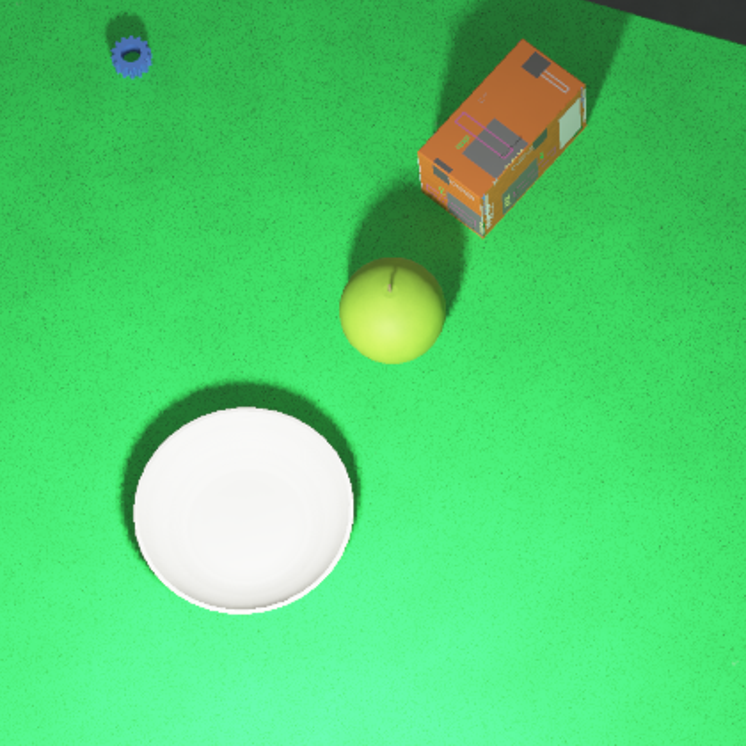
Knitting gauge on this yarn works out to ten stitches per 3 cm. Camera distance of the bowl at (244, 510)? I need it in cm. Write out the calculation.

True size ~ 16.4 cm
Endpoints: (134, 511), (352, 511)
Size in pixels = 352 - 134 = 218 px
Focal length ~ 4940 px
Distance from the camera = focal length * true size / size in pixels = 4940 * 16.4 / 218 = 371.6 cm
